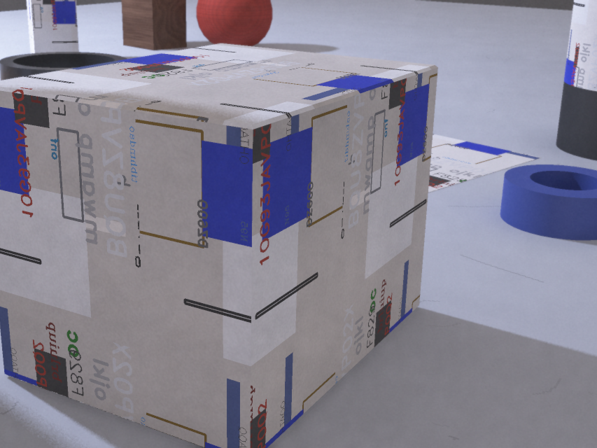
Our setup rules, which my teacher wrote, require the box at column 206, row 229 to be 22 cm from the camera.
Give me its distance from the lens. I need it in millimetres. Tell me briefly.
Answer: I'd estimate 192mm.
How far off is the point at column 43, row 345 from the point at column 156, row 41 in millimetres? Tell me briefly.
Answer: 705mm
